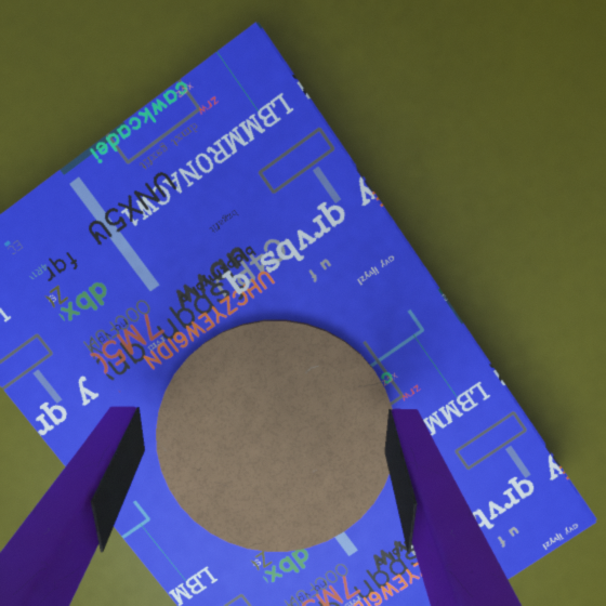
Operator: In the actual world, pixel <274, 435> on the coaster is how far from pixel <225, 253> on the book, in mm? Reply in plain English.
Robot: Measured in 3D, the distance from pixel <274, 435> on the coaster to pixel <225, 253> on the book is 69 millimetres.
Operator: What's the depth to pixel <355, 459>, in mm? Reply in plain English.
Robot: Pixel <355, 459> is at a depth of 191 millimetres.
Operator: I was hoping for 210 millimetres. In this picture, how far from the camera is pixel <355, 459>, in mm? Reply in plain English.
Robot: Along the camera's viewing axis, pixel <355, 459> is 191 millimetres out.
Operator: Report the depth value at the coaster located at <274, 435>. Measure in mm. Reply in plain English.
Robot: The coaster located at <274, 435> has a depth from the camera of 190 millimetres.
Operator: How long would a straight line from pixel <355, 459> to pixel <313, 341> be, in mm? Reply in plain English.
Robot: Measured point to point, pixel <355, 459> and pixel <313, 341> are 47 millimetres apart.
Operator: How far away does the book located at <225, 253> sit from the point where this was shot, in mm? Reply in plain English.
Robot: The camera is separated from the book located at <225, 253> by 186 millimetres.
